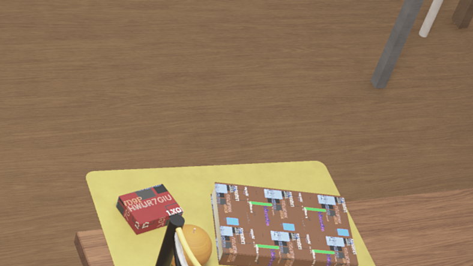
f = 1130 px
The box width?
The true width of the box is 0.09 metres.

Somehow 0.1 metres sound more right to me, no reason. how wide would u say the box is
The true width of the box is 0.09 metres.

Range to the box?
Seen from the camera, the box lies at a depth of 1.83 metres.

